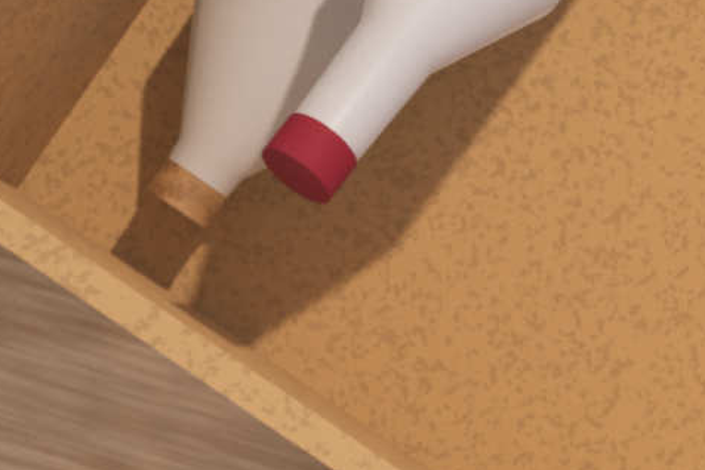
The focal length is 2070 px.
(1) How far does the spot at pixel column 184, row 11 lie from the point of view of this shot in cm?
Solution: The distance between the lens and the spot at pixel column 184, row 11 is 93.8 centimetres.
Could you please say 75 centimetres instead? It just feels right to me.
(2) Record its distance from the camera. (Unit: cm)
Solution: The spot at pixel column 184, row 11 is at a depth of 93.8 centimetres.
